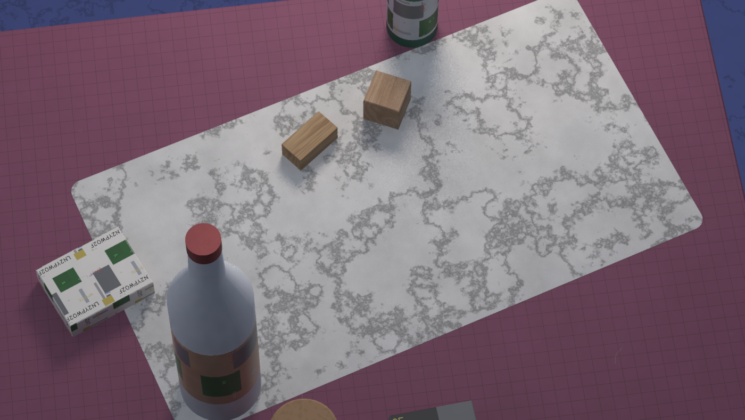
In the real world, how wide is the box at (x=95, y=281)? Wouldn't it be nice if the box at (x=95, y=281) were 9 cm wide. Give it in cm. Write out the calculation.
Distance from the camera ~ 238.0 cm
Endpoints: (53, 304), (137, 258)
Span in pixels = sqrt((137 - 53)**2 + (304 - 258)**2) = 96 px
Focal length ~ 2530 px
True span = distance from the camera * span in pixels / focal length = 238.0 * 96 / 2530 = 9.0 cm
